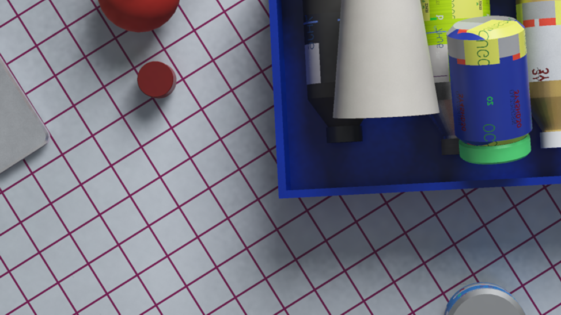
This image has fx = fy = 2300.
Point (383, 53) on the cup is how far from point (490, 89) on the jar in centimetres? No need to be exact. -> Measured point to point, point (490, 89) on the jar and point (383, 53) on the cup are 9 cm apart.
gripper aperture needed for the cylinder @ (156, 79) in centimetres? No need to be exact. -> The width of the cylinder @ (156, 79) is 3 cm.
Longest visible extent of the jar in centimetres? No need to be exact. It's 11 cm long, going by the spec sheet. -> The longest visible dimension of the jar is 11 cm.
